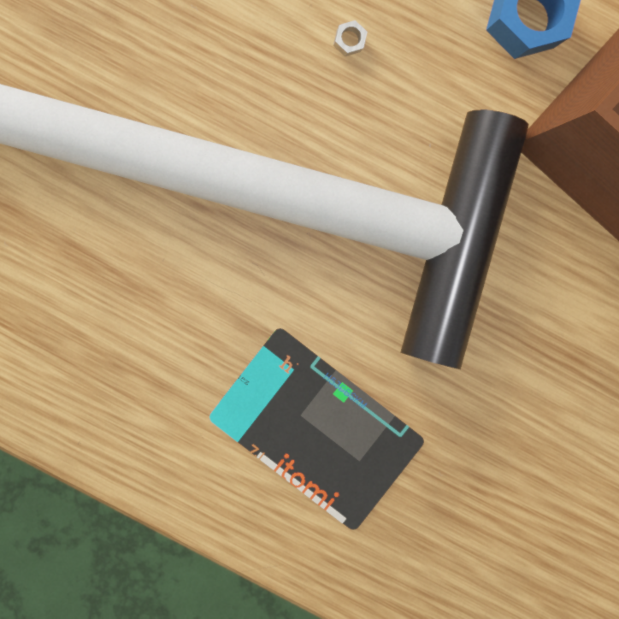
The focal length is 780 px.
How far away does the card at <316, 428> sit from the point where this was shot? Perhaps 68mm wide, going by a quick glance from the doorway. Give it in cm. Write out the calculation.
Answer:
Physical span ≈ 5.4 cm
Opposite edges: (280, 475), (352, 383)
Span in pixels = sqrt((352 - 280)^2 + (475 - 383)^2) = 117 px
Depth = focal length * physical span / span in pixels = 780 * 5.4 / 117 = 36.0 cm
